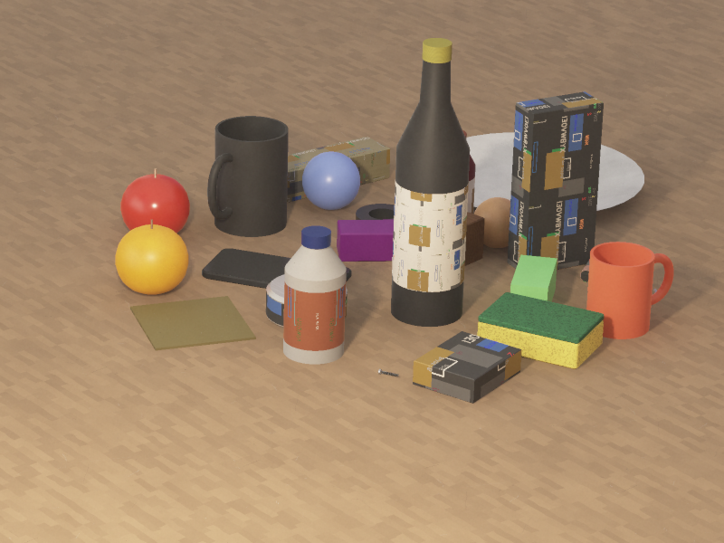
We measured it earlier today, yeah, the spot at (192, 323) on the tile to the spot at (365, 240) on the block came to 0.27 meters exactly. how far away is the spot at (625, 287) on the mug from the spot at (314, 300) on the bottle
Approx. 0.35 meters.
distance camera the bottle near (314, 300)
Approx. 3.05 meters.
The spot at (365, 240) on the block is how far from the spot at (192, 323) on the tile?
0.27 meters.
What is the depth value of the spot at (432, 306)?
Approx. 3.17 meters.
